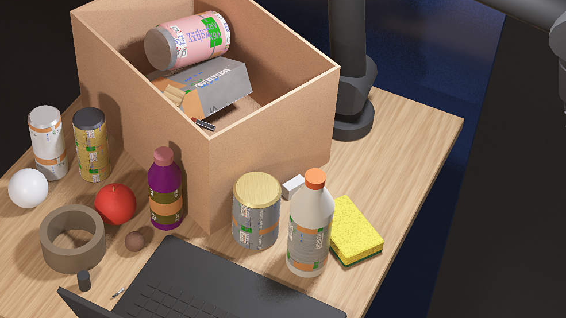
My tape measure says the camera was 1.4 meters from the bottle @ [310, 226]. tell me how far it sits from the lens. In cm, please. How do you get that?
Depth ≈ 140.0 cm (given)
Answer: 140.0 cm
